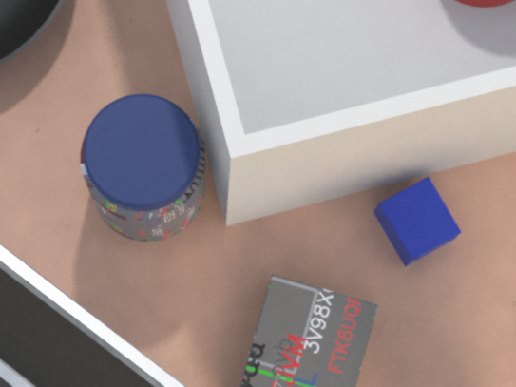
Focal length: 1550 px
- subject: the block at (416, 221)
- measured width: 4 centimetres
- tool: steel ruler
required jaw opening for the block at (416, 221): 4 centimetres.
